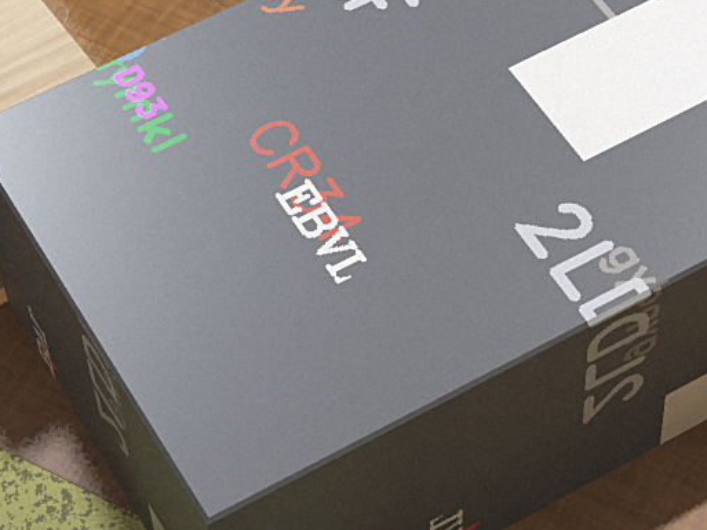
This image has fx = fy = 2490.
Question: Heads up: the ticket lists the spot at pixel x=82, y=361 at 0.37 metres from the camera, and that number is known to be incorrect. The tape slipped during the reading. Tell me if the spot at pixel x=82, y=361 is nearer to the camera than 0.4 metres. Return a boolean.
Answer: False

